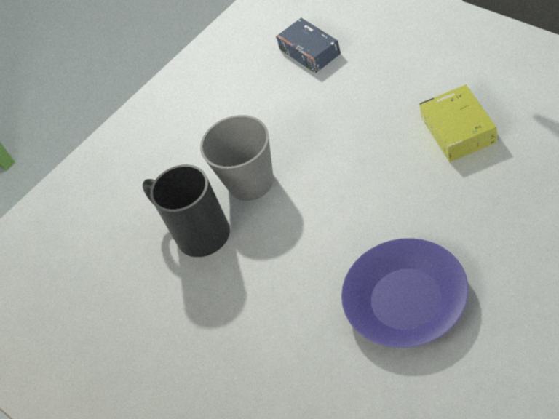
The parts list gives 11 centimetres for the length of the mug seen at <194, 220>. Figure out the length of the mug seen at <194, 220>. 11 centimetres.
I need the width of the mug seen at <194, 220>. Around 6.5 centimetres.
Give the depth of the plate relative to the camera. Around 95.4 centimetres.
